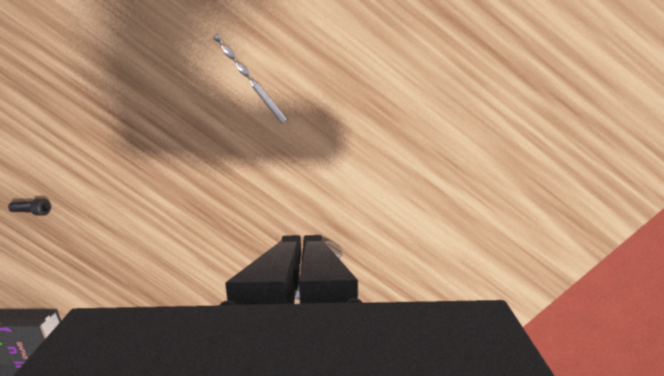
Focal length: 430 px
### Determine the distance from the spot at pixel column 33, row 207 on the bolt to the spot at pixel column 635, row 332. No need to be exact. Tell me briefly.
About 133 centimeters.

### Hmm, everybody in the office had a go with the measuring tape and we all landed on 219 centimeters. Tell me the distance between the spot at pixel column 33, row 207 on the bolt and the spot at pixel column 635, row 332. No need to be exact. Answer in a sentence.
It's 219 centimeters, as stated.

